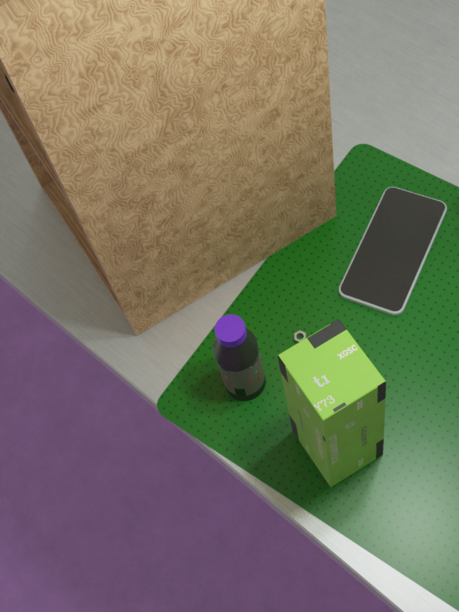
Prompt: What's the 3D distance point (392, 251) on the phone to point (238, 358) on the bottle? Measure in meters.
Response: 0.254 metres

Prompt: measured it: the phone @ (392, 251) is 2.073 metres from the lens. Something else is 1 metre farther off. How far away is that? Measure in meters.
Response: 3.073 metres

